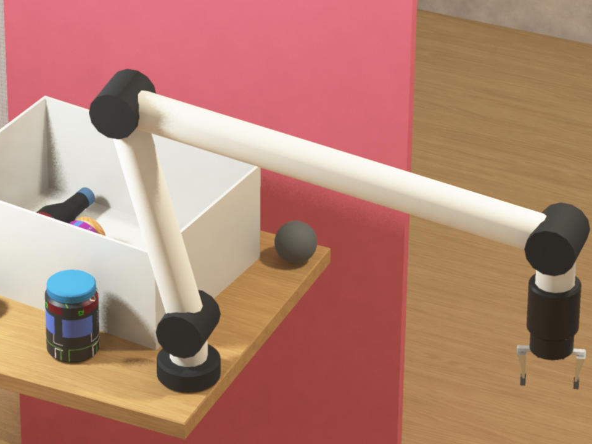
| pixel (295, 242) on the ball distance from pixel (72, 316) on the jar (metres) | 0.4 |
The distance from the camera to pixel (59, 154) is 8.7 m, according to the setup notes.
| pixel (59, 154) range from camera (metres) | 8.7 |
